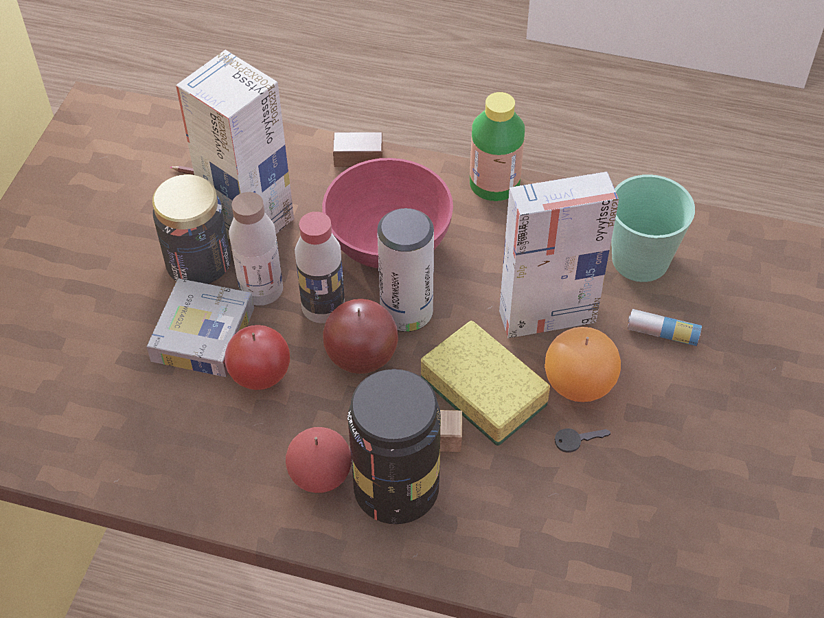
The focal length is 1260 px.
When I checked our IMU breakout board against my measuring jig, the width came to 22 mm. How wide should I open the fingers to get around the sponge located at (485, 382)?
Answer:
Around 75 mm.
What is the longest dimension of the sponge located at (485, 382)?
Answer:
Around 112 mm.
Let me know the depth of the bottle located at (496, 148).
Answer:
Around 1307 mm.
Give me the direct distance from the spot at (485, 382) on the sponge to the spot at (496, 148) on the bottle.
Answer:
Around 266 mm.
